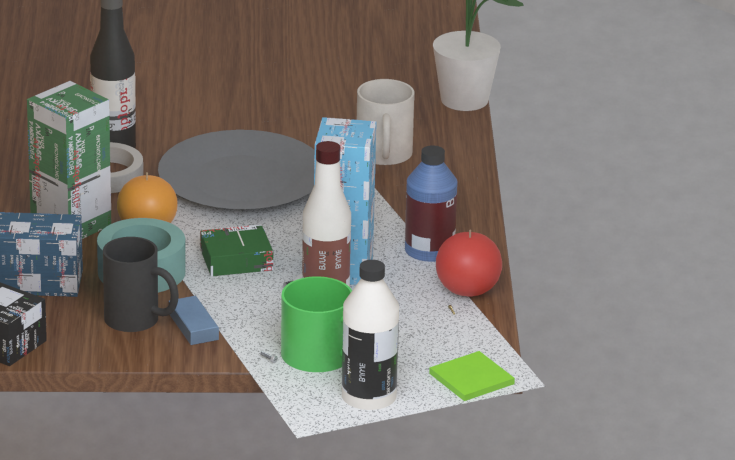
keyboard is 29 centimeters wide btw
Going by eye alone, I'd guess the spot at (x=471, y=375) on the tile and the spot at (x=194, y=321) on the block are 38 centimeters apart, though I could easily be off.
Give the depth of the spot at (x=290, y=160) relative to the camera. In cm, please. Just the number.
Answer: 454
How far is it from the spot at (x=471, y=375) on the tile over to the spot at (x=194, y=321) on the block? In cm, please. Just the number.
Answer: 35
